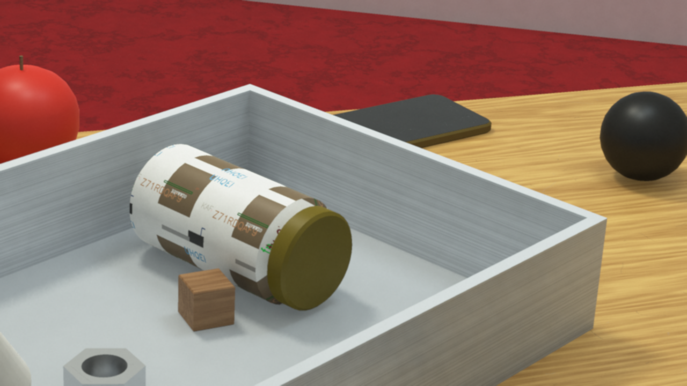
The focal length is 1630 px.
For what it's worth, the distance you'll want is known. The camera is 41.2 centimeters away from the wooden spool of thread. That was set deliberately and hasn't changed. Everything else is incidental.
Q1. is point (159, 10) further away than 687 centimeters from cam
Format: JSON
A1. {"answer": false}

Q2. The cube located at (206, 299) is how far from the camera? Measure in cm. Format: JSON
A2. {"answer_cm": 96.1}

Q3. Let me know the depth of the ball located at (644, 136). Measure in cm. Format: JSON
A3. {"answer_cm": 117.6}

